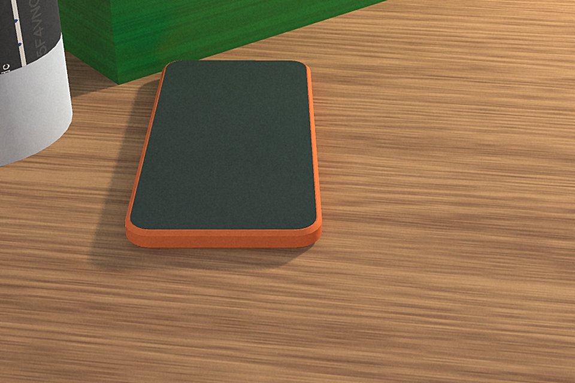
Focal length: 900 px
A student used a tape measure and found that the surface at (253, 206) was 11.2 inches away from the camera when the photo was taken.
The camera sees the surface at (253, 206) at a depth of 11.2 inches.
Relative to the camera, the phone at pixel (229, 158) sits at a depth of 12.2 inches.
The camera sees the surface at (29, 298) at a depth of 10.1 inches.
